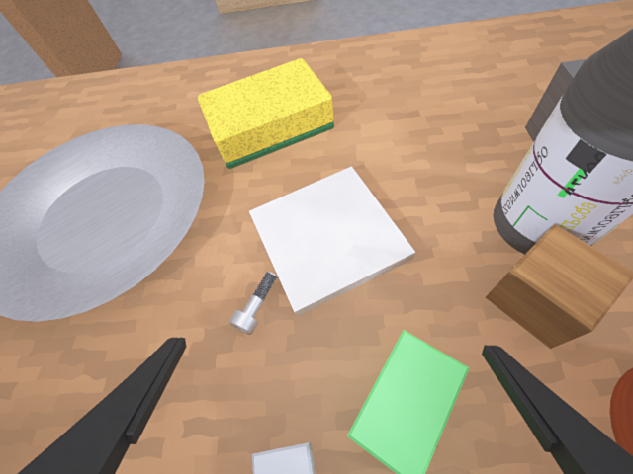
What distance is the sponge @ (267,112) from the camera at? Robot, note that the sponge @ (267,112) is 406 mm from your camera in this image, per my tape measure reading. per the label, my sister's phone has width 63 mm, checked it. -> 406 mm.
